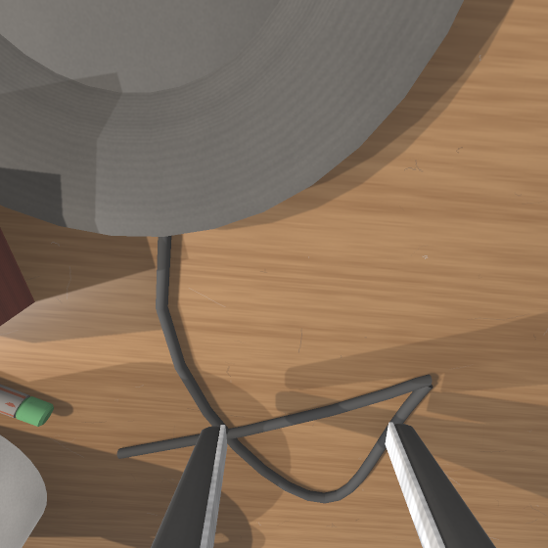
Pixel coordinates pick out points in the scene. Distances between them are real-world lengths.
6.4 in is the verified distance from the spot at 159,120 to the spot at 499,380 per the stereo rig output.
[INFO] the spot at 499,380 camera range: 5.6 in
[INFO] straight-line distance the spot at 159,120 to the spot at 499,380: 6.4 in
